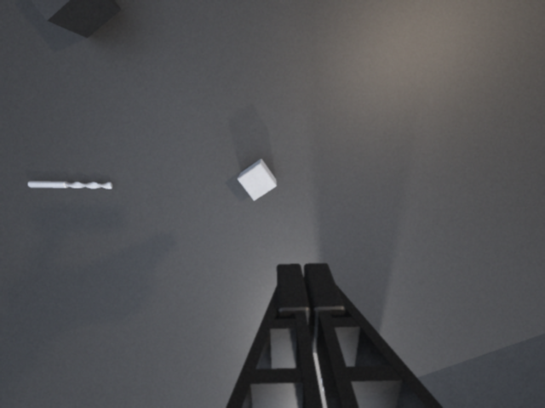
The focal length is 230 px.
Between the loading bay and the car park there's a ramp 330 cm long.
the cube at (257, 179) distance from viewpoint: 23 cm
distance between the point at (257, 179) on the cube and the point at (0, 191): 30 cm
